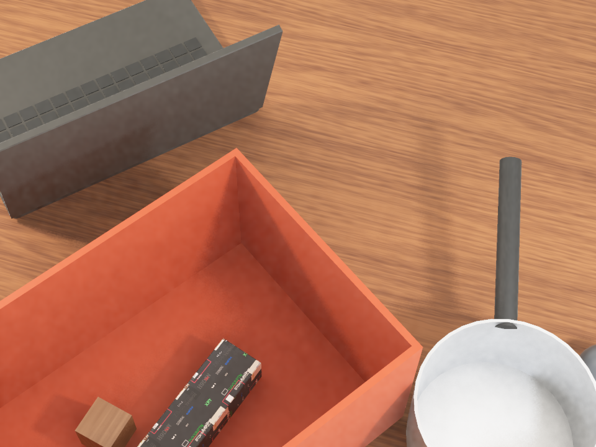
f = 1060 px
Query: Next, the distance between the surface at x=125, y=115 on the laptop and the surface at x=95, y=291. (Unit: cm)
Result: roughly 17.6cm
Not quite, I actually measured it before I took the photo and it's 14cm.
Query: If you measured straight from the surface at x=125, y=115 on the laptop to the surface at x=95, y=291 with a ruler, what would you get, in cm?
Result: 14cm
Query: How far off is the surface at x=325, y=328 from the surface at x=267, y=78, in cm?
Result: roughly 22.3cm
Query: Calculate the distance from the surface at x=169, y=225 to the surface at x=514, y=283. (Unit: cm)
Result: roughly 26.5cm
